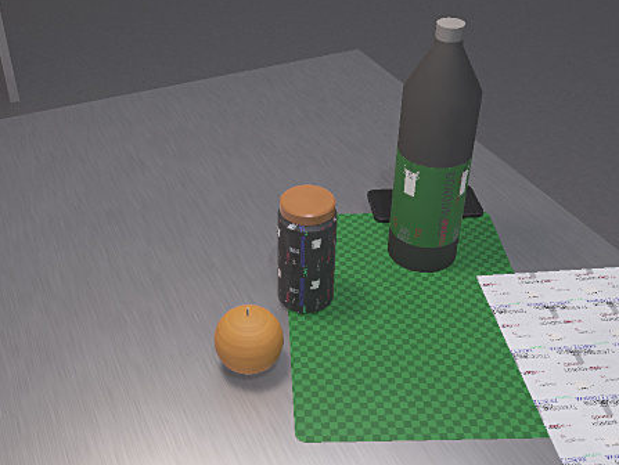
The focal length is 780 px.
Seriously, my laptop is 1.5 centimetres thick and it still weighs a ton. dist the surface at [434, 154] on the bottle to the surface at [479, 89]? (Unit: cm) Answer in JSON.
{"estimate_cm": 8.7}

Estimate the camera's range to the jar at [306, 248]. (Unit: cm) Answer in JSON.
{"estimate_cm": 86.4}

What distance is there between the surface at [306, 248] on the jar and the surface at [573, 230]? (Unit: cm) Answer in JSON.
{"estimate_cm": 41.5}

